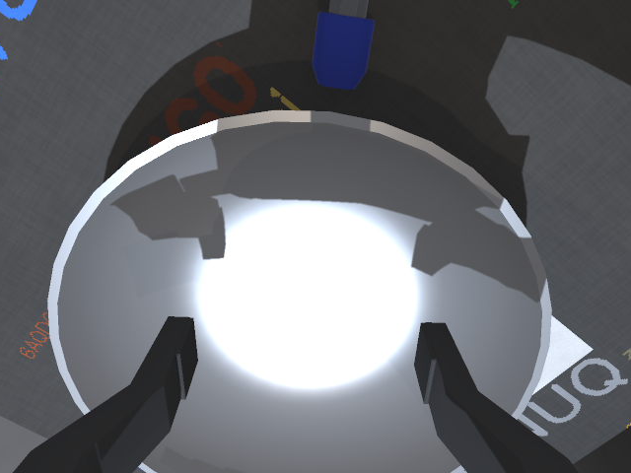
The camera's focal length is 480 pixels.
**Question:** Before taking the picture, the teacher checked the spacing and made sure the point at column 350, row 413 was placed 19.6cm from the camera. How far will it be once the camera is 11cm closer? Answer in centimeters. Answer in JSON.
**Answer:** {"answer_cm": 8.6}

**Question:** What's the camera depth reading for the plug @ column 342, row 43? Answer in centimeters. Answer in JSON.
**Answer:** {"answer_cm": 13.8}

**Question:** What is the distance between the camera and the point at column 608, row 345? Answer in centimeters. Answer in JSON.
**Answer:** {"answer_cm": 19.6}

